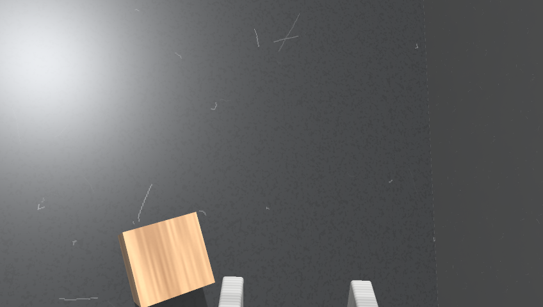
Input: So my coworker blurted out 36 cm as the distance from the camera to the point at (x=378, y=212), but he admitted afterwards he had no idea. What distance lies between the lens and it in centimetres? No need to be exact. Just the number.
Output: 31
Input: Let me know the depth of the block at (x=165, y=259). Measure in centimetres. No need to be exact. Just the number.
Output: 21
